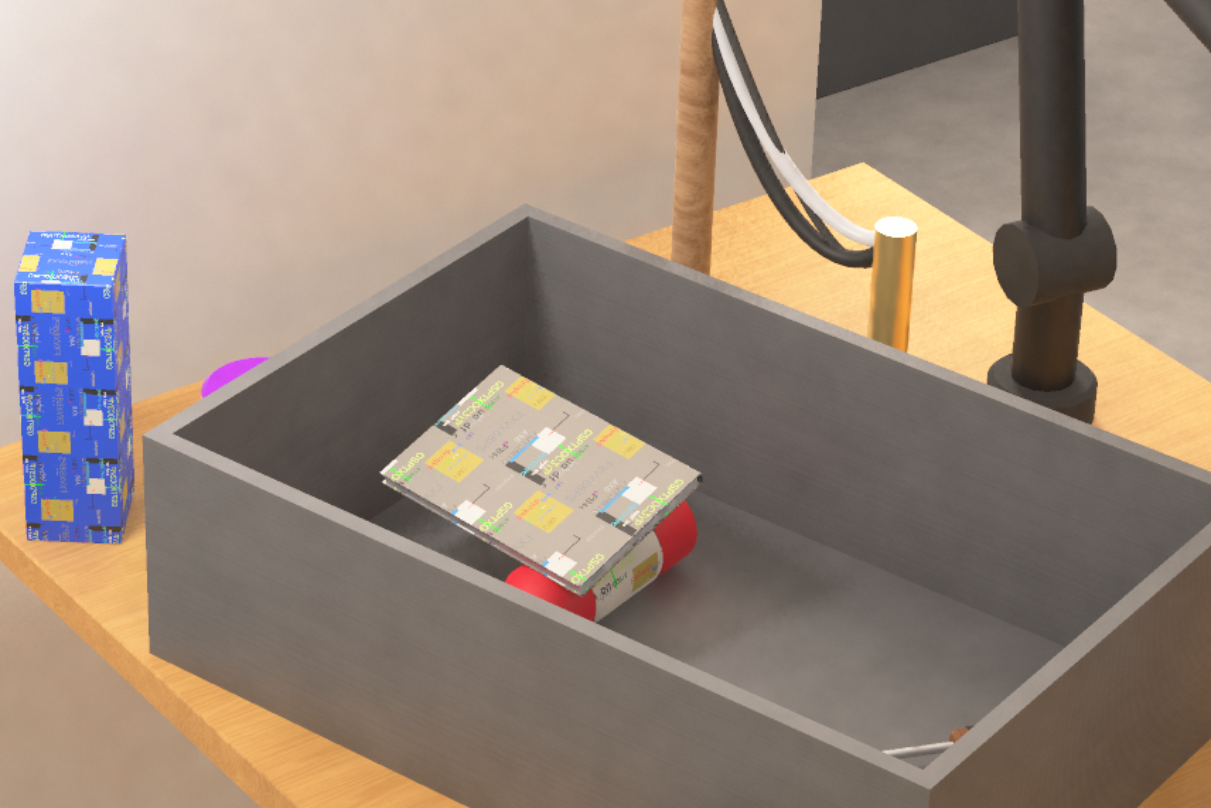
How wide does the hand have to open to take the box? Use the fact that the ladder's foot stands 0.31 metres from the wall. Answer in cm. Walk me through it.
Distance from the camera ≈ 278.2 cm
Opposite edges: (20, 389), (130, 385)
Apparent size = sqrt((130 - 20)^2 + (389 - 385)^2) = 110 px
Focal length ≈ 4140 px
True size = distance from the camera * apparent size / focal length = 278.2 * 110 / 4140 = 7.4 cm
